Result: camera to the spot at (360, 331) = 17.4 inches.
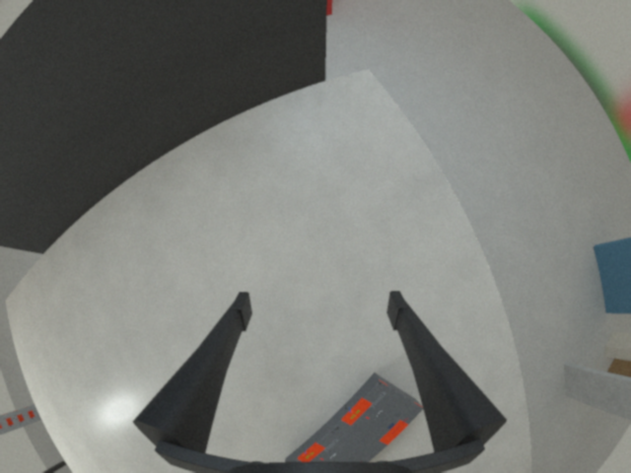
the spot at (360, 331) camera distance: 17.4 inches
